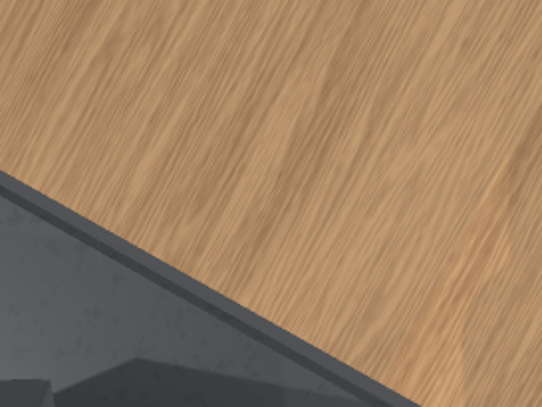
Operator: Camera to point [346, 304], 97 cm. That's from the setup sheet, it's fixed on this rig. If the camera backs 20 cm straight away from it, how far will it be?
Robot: It works out to 117 cm.
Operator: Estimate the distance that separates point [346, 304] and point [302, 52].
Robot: Straight line: 24.3 cm.
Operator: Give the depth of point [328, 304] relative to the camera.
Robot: Depth: 97.3 cm.
